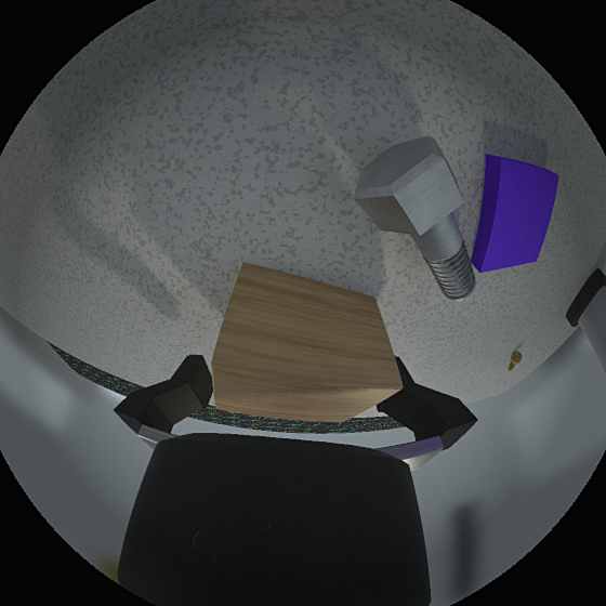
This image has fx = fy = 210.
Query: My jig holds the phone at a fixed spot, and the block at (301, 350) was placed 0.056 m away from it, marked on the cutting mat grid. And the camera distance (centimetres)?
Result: 5.6
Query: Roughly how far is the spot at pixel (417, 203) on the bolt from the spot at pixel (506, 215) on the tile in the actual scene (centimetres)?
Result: 5.7
